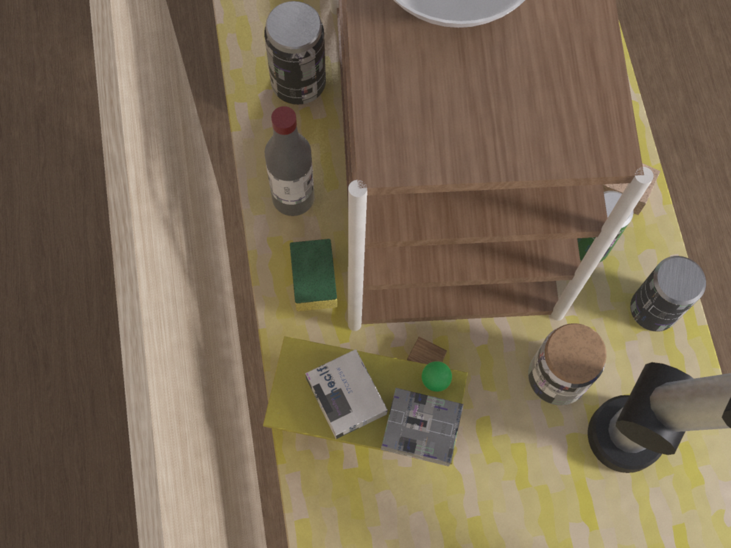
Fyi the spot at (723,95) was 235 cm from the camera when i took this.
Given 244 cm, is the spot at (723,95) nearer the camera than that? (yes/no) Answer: yes
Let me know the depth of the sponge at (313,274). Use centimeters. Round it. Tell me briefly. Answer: Relative to the camera, the sponge at (313,274) sits at a depth of 127 cm.
